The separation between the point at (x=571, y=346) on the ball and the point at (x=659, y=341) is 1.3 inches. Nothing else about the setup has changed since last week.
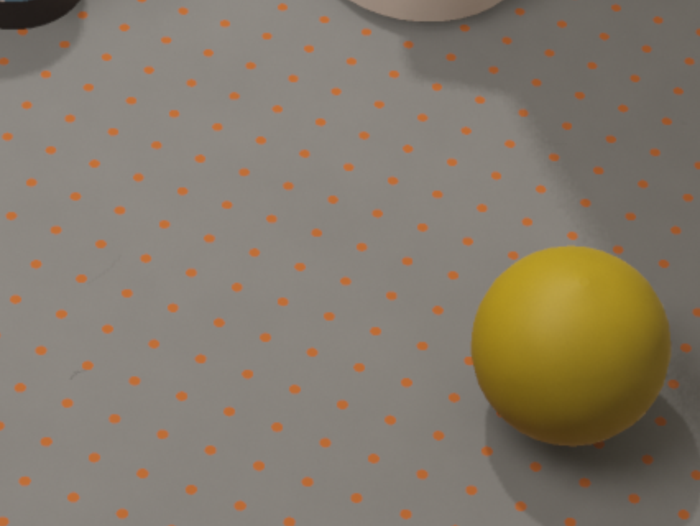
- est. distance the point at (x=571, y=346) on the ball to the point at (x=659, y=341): 1.3 inches.
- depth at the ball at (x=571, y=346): 31.6 inches.
